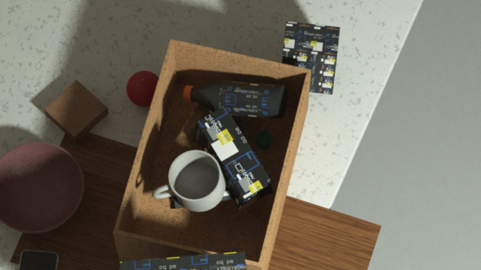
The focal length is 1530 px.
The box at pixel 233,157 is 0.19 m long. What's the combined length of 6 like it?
1.14 m
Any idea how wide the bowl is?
~0.19 m
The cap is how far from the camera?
~3.11 m
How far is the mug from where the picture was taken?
~2.96 m
